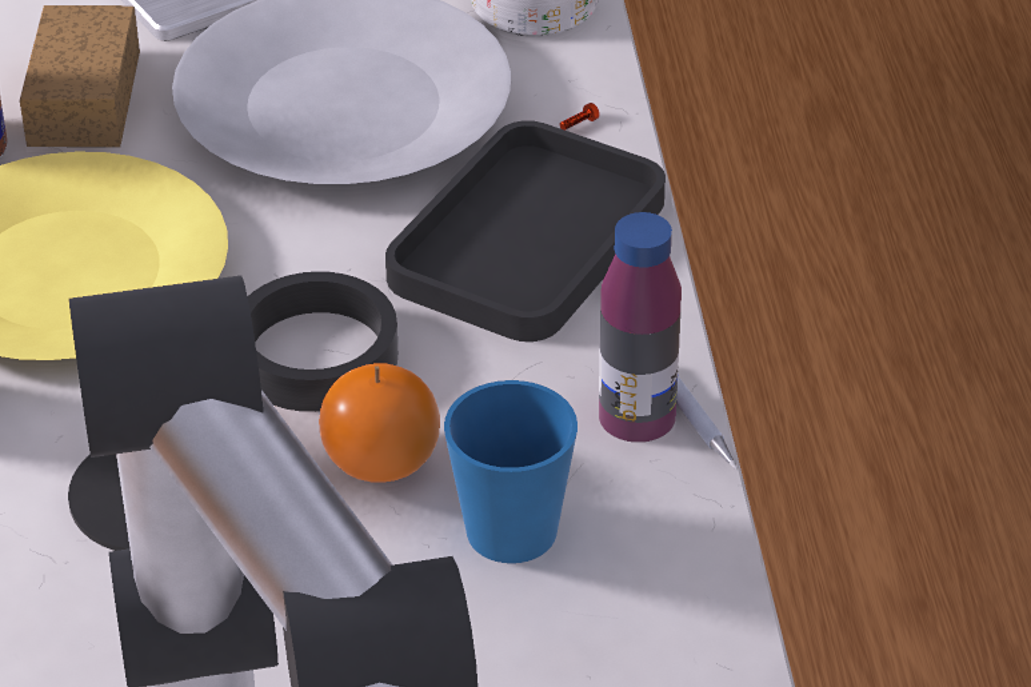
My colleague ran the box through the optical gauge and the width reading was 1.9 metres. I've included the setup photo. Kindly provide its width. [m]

That 1.9 metres doesn't fit this picture. I'd estimate 0.07 metres.

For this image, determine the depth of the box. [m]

Looks like 1.69 metres.

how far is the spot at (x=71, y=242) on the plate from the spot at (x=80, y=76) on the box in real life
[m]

roughly 0.13 metres

